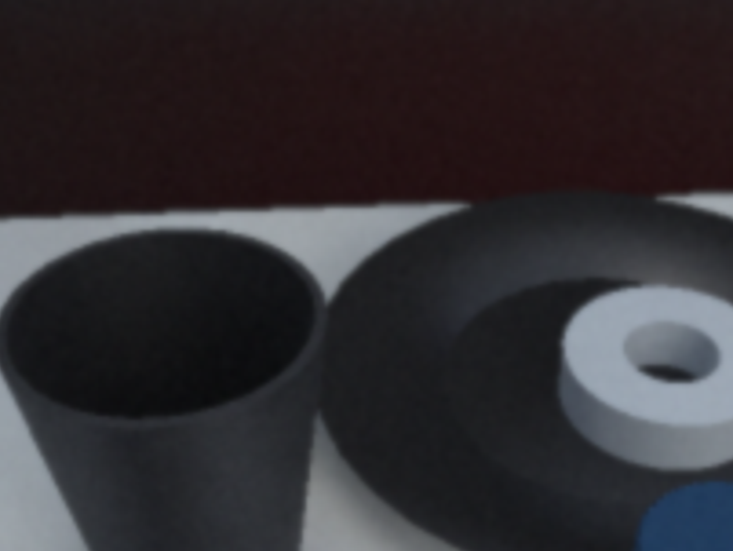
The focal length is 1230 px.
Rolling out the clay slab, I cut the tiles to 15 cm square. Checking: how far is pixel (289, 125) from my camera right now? 66 cm.
